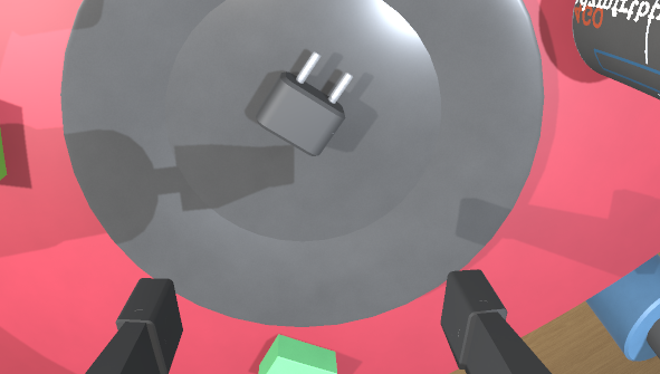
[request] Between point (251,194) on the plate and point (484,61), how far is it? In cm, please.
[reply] 14.9
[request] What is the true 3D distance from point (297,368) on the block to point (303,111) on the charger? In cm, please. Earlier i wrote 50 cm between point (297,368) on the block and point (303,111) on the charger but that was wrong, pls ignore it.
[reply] 18.2
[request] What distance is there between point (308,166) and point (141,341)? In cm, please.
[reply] 17
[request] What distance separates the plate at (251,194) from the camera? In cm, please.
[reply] 25.7
